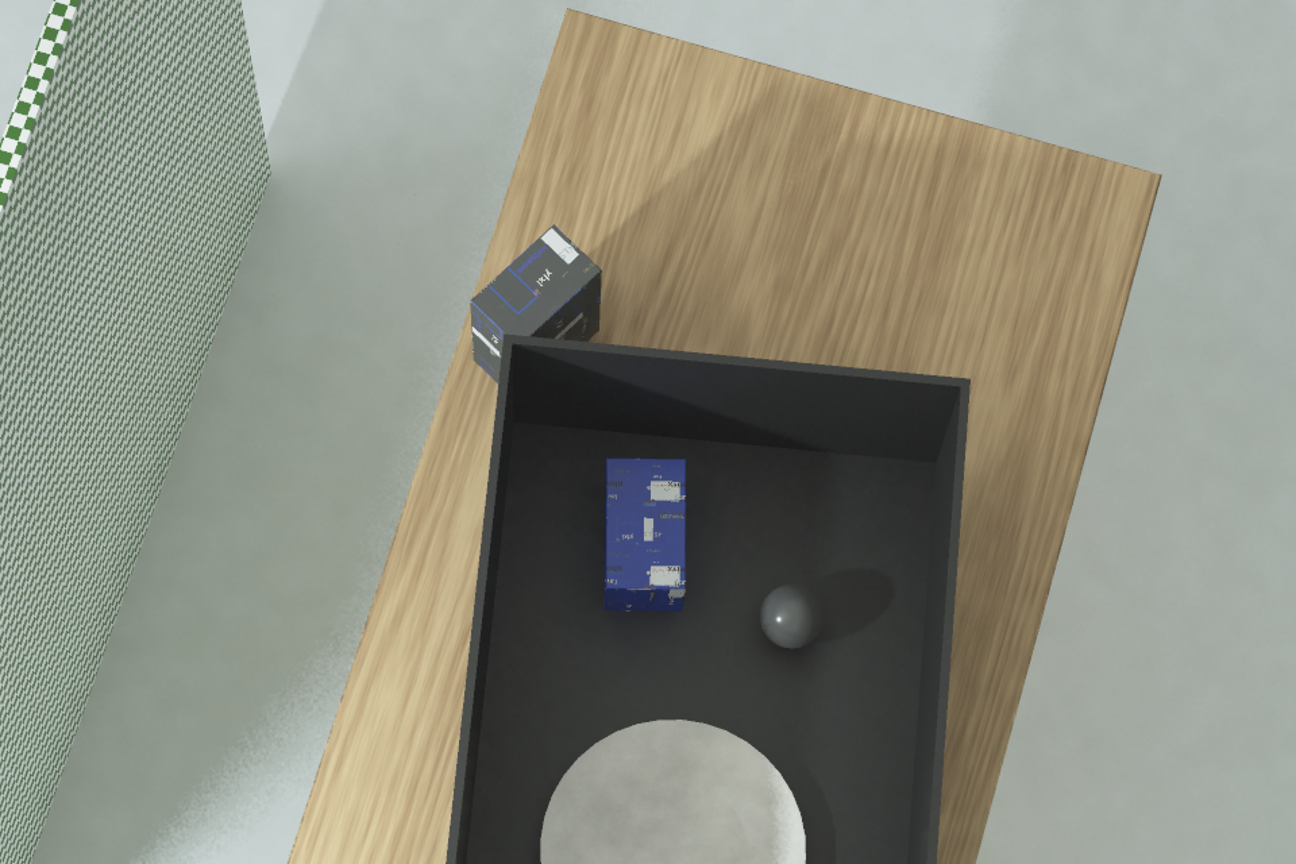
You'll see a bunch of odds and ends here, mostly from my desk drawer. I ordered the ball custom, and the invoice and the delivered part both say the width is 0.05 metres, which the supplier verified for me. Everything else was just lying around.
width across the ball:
0.05 metres
